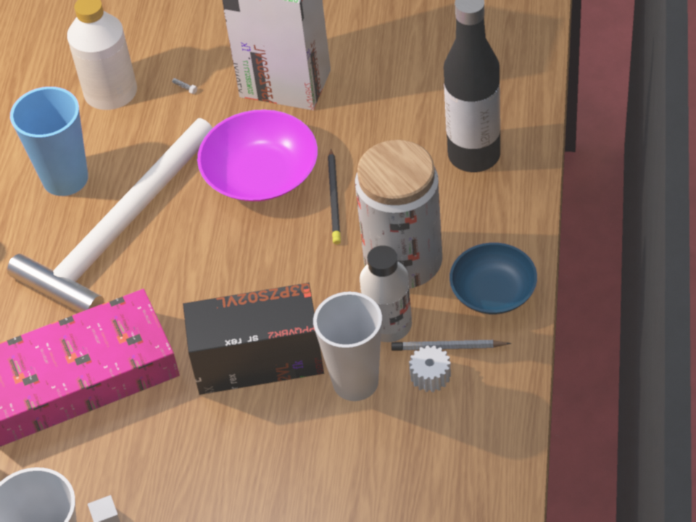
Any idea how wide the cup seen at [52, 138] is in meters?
Maybe 0.06 m.
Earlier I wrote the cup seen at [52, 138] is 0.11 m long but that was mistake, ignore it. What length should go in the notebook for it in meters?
0.12 m end to end.
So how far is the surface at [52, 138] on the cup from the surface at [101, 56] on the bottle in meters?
Straight line: 0.14 m.
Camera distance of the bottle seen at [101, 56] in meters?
About 1.97 m from the camera.
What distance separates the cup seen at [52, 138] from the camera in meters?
Roughly 1.87 m.
